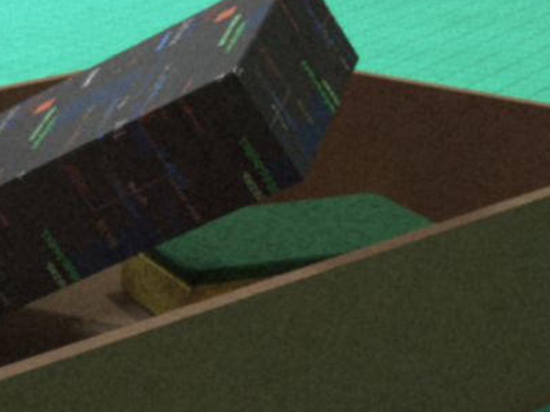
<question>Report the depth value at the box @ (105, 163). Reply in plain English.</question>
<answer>Measured from the camera, the box @ (105, 163) is 24.8 in away.</answer>
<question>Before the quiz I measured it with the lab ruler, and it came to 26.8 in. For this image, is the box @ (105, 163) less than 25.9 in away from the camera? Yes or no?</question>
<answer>no</answer>
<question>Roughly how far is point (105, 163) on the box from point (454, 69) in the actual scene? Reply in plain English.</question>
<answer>A string stretched from point (105, 163) on the box to point (454, 69) would measure 26.7 in.</answer>
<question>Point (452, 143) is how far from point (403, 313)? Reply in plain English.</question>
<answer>From point (403, 313) to point (452, 143) it is 9.6 in.</answer>
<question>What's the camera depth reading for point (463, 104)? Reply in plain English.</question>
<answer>The distance from the camera to point (463, 104) is 34.2 in.</answer>
